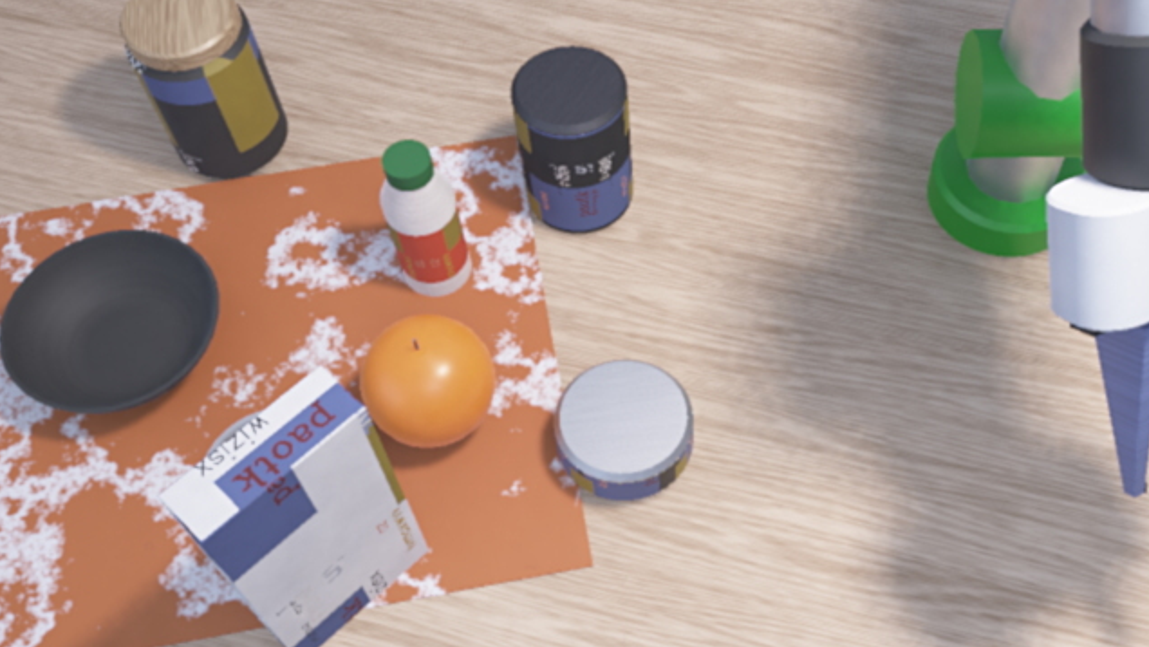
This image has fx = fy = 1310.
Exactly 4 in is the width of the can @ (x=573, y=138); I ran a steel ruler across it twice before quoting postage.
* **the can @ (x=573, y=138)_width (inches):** 4
